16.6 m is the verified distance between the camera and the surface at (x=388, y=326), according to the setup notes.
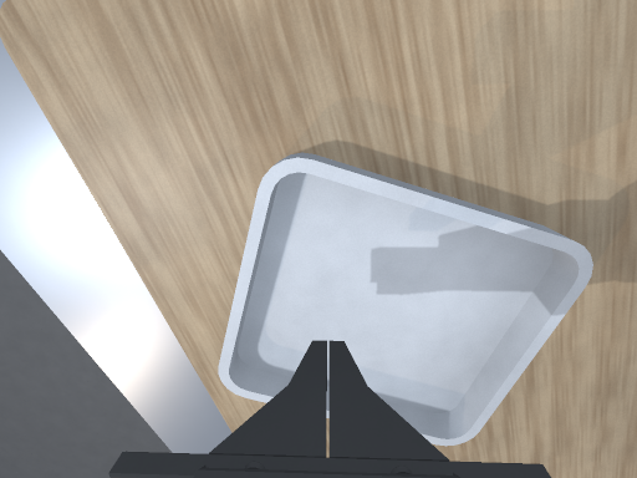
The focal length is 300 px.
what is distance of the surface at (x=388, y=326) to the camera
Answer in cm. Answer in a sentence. That 16.6 m doesn't fit this picture. I'd estimate 16.6cm.
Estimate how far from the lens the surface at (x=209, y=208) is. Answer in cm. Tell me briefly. About 14.8cm.
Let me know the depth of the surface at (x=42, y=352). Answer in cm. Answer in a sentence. The surface at (x=42, y=352) sits about 105.2cm away.
